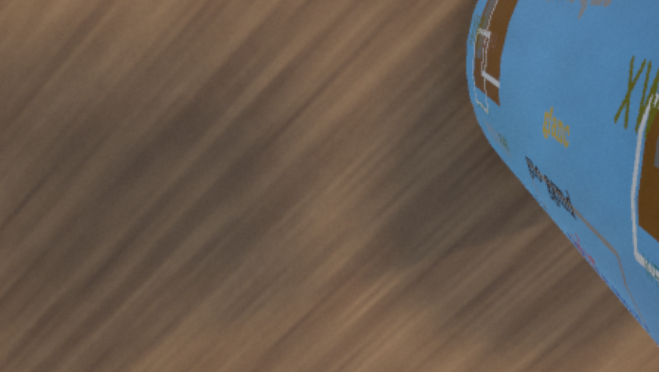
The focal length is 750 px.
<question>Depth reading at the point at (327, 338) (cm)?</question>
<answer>18.4</answer>
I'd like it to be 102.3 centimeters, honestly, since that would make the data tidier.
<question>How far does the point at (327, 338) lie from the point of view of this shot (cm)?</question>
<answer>18.4</answer>
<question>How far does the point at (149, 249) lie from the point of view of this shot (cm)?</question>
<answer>17.9</answer>
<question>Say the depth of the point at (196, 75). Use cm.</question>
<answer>16.8</answer>
